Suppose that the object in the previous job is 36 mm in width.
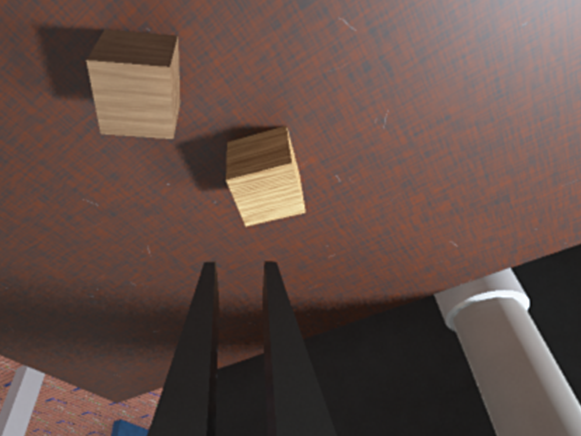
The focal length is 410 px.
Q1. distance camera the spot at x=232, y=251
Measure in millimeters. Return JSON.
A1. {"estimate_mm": 417}

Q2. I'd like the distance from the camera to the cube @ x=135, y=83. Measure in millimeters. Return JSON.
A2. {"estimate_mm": 240}

